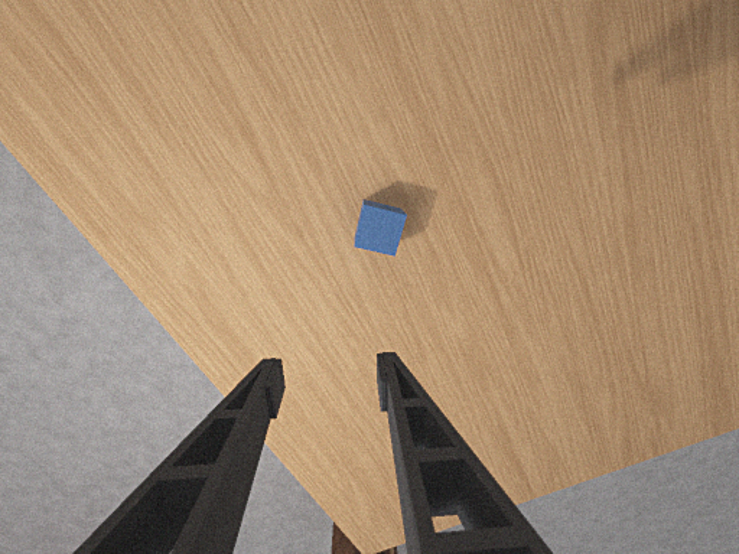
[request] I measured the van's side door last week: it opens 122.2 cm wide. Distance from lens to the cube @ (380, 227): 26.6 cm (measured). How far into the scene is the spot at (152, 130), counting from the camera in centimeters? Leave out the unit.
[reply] 26.7
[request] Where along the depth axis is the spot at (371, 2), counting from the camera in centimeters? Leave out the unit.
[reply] 24
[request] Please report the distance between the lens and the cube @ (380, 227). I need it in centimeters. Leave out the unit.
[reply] 26.6
